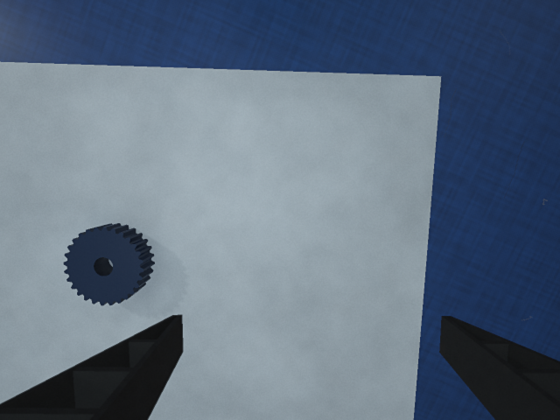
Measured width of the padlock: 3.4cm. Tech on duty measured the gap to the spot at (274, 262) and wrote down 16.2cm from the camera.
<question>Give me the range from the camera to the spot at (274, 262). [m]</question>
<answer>Measured from the camera, the spot at (274, 262) is 0.162 m away.</answer>
